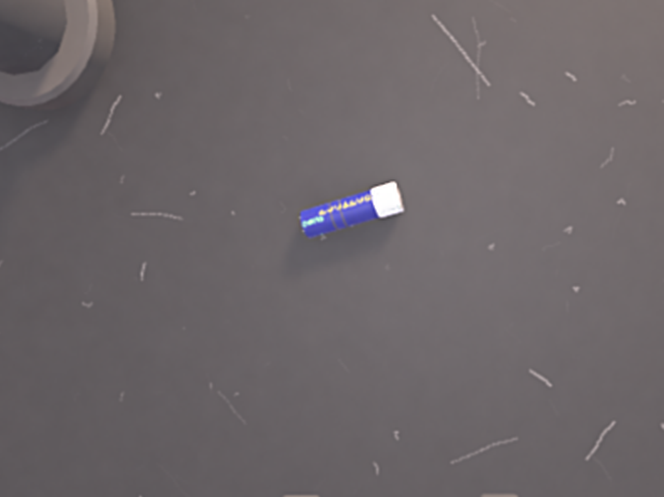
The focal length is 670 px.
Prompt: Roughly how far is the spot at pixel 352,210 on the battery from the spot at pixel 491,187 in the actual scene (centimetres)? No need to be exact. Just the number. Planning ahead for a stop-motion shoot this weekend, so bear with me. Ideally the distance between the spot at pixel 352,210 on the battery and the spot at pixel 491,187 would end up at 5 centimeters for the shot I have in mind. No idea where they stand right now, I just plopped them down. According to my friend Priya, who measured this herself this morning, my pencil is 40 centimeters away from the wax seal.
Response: 7

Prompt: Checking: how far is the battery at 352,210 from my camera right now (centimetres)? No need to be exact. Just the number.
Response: 33

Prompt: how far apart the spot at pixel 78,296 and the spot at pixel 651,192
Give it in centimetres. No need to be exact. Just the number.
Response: 31

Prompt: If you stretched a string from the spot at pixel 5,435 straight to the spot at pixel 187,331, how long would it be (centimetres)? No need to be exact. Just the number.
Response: 14

